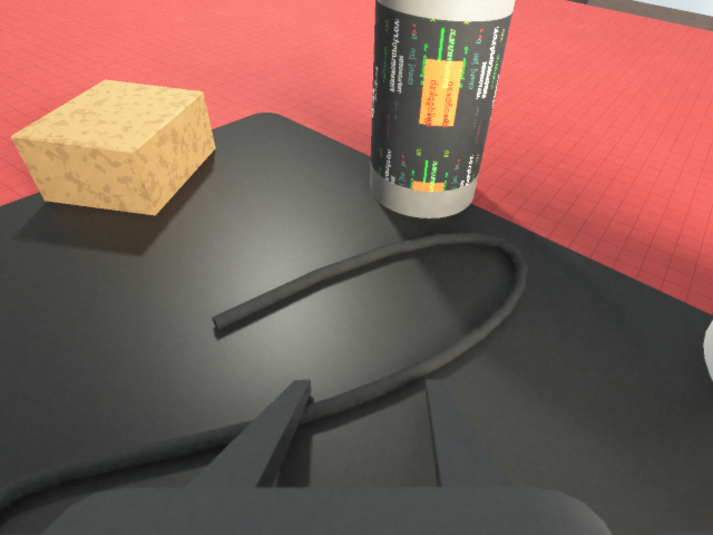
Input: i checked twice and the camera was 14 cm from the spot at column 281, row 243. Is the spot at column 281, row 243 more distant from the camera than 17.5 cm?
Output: No.
